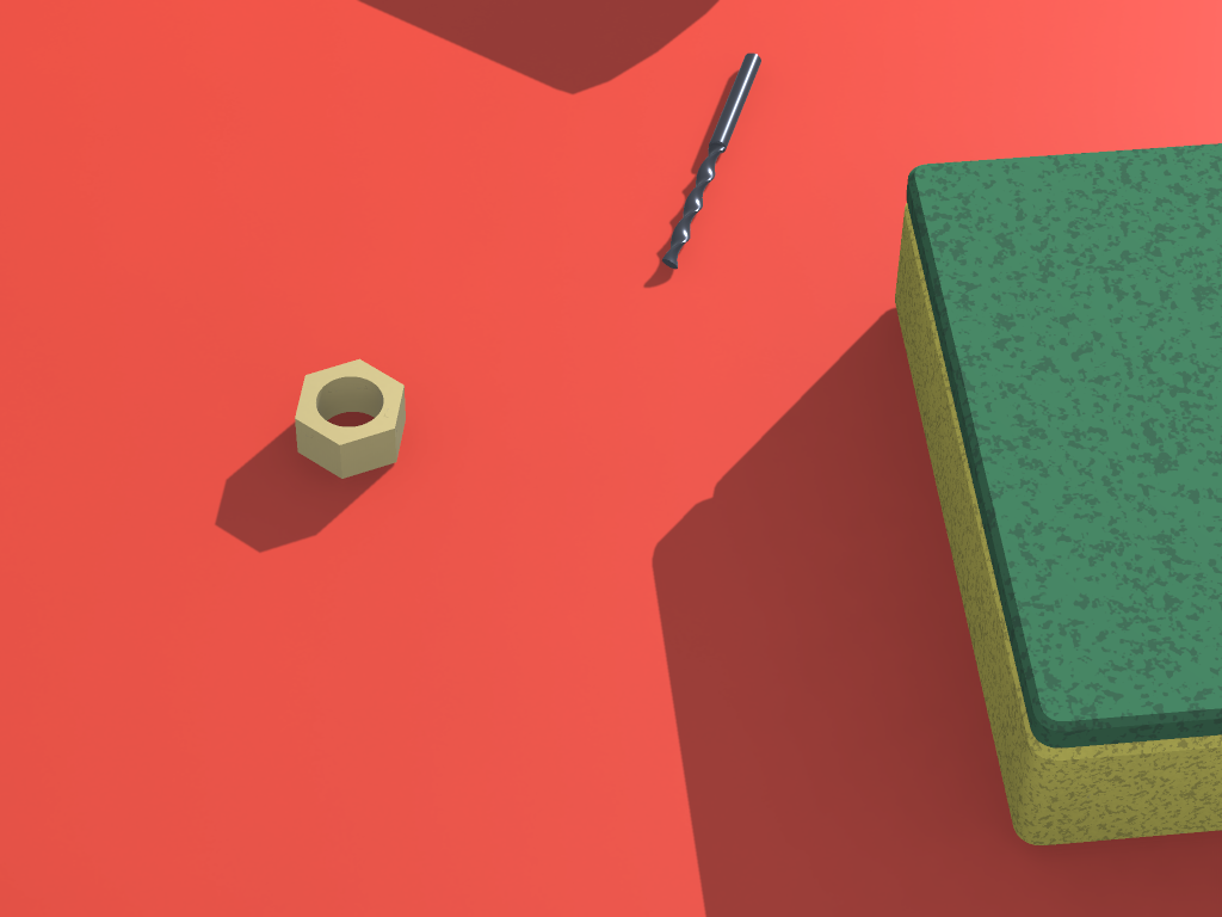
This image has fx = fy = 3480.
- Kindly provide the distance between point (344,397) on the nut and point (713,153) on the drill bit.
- about 3.3 in
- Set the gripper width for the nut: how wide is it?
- about 0.7 in
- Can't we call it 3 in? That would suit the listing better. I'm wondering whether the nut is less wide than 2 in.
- yes
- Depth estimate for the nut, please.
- about 22.1 in
